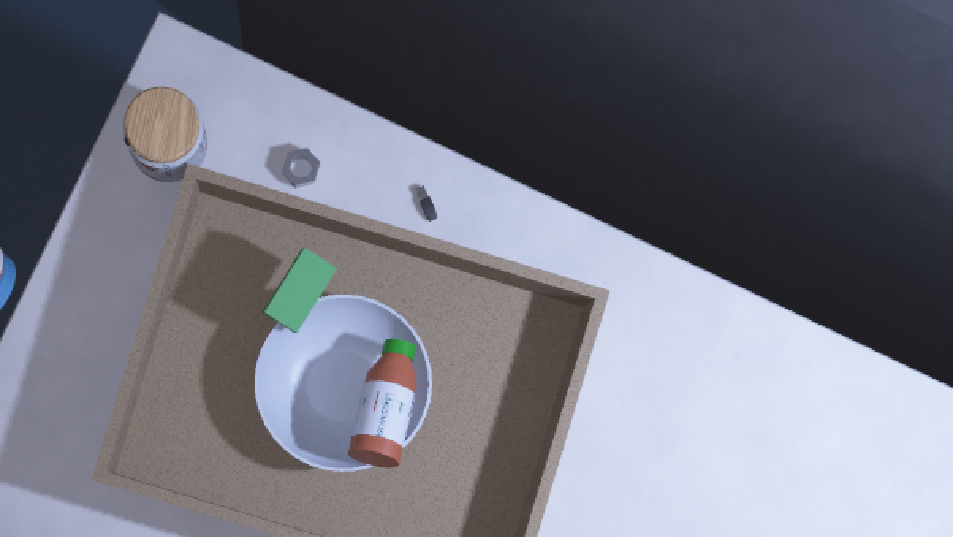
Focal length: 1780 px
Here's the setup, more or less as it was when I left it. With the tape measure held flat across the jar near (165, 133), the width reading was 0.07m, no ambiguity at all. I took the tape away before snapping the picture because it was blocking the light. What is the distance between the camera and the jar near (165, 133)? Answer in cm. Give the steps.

Physical span ≈ 7.0 cm (from the question)
Opposite edges: (130, 151), (200, 116)
Span in pixels = √((200 − 130)² + (151 − 116)²) = 78 px
Depth = focal length × physical span ÷ span in pixels = 1780 × 7.0 ÷ 78 = 159.7 cm
